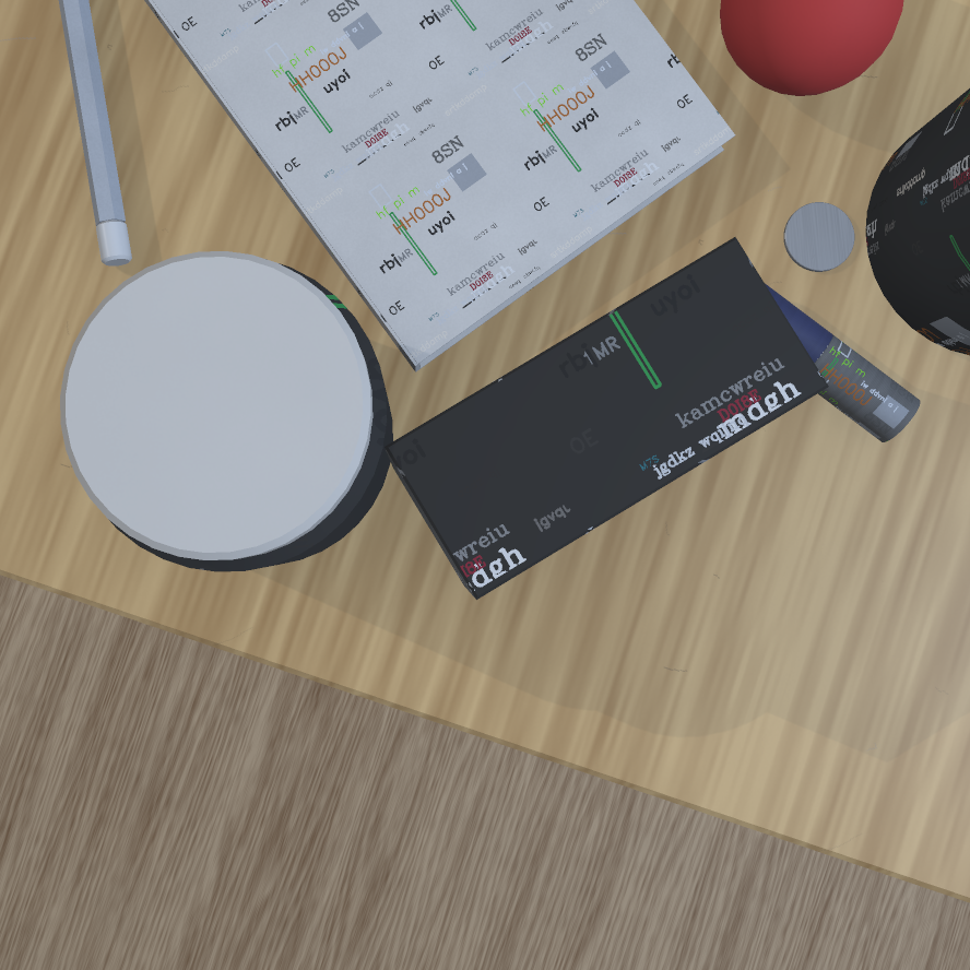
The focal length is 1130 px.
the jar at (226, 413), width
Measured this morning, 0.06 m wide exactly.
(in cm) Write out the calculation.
Physical size ≈ 6.0 cm (given)
No estimate is needed, so the answer is 6.0 cm.
